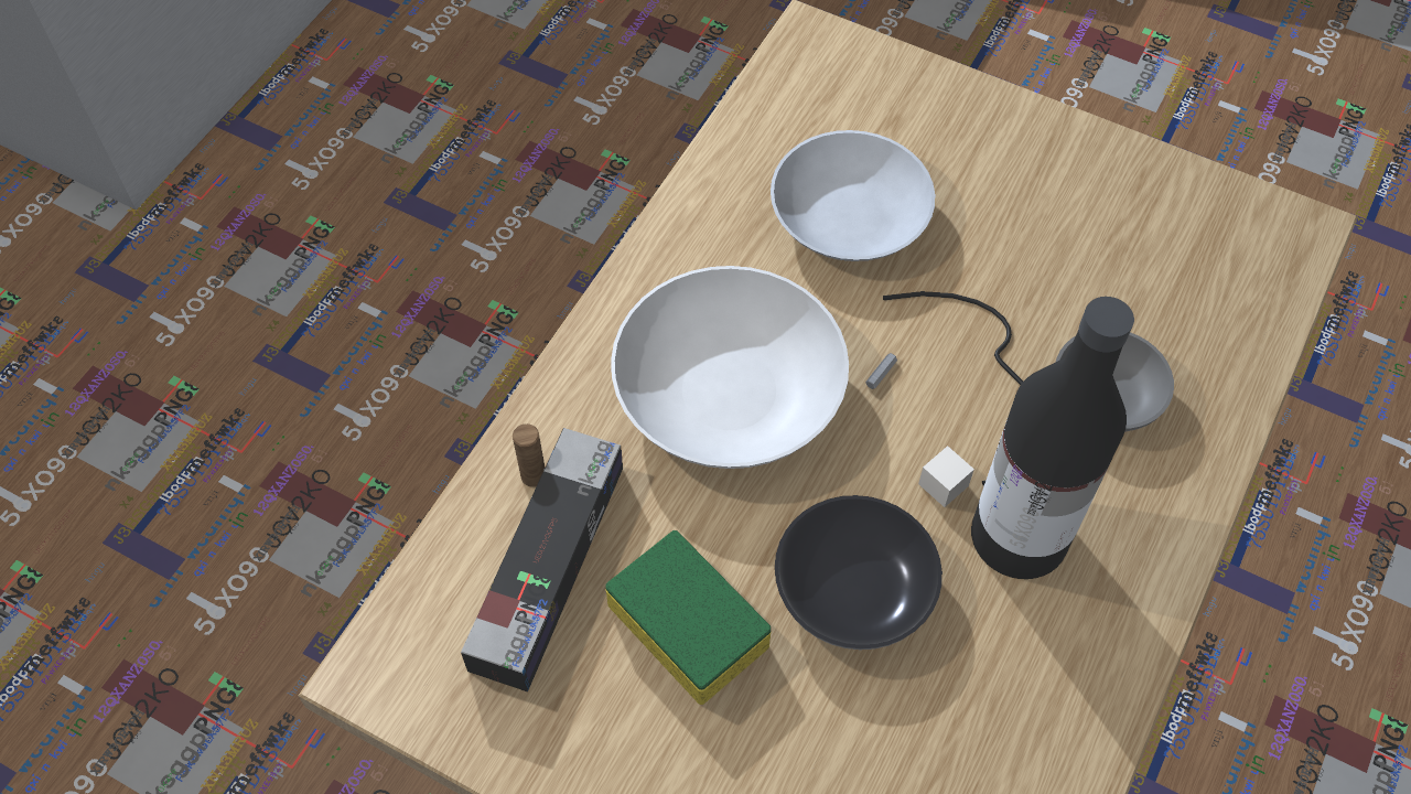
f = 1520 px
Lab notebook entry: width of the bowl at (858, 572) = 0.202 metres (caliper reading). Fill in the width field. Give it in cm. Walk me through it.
Real span = 20.2 cm, as given
There's nothing to calculate: the width is 20.2 cm.
